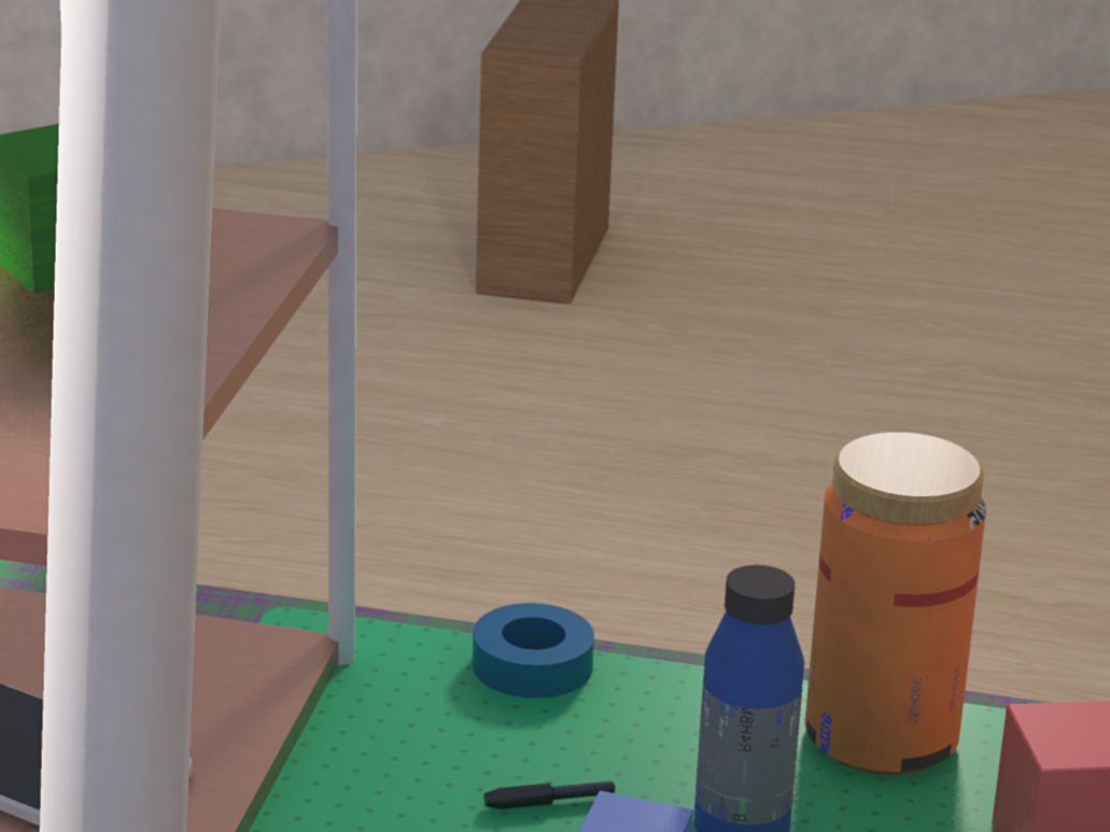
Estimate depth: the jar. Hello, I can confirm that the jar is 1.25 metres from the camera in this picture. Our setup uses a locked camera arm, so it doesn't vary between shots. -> 1.25 metres
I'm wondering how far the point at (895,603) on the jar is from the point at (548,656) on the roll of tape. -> Approx. 0.19 metres
